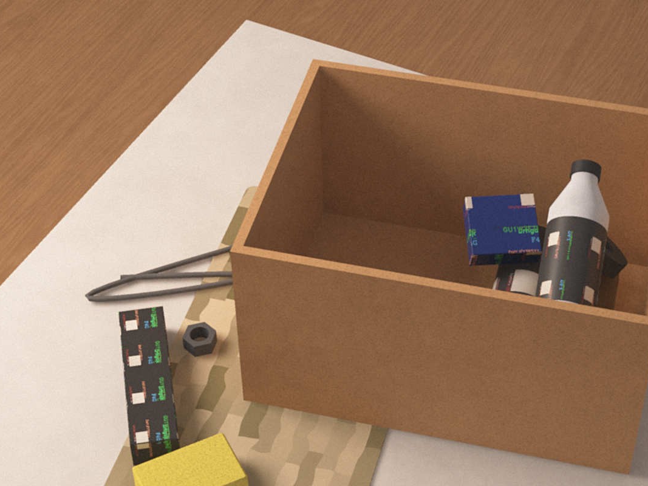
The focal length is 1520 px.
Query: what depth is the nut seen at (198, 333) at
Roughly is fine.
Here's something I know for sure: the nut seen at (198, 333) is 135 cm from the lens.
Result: Depth: 135 cm.
